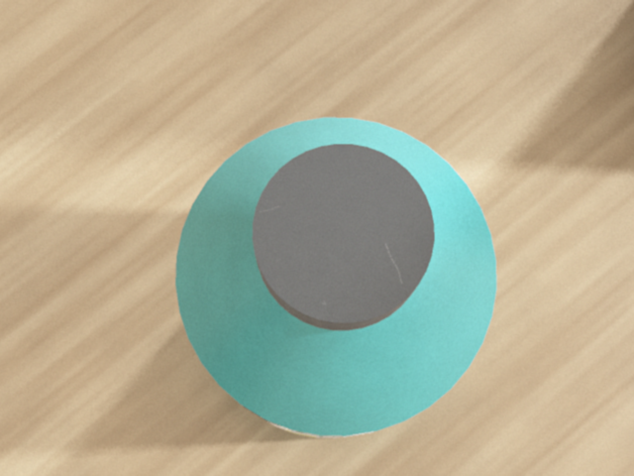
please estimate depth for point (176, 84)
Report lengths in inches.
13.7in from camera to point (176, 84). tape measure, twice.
13.7in
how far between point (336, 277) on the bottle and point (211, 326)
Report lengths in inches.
1.7in
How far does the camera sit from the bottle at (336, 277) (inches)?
7.4in
